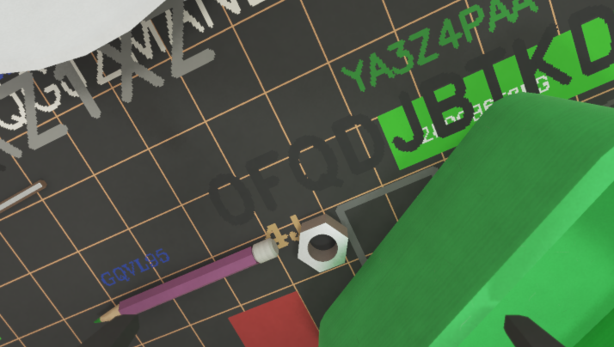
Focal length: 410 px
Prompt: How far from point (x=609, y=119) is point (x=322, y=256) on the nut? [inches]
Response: ~4.3 inches

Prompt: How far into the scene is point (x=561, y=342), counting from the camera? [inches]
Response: ~7 inches

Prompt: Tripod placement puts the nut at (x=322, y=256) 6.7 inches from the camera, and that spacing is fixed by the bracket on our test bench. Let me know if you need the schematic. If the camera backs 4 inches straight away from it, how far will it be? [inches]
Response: 10.7 inches

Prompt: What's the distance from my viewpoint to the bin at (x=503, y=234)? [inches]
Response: ~4 inches

